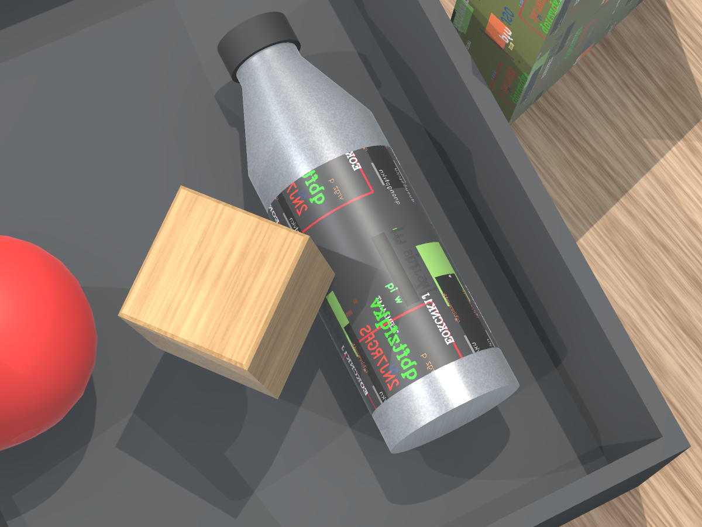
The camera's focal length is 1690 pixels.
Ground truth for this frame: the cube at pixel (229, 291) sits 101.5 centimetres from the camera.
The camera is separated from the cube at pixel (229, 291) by 101.5 centimetres.
